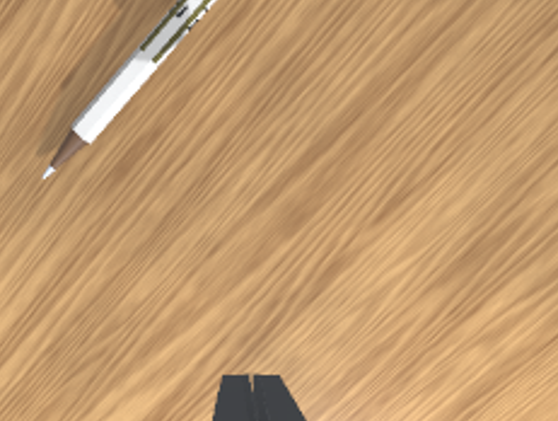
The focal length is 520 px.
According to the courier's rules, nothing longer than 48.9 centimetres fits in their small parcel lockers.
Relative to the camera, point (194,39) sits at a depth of 18 centimetres.
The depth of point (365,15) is 18.4 centimetres.
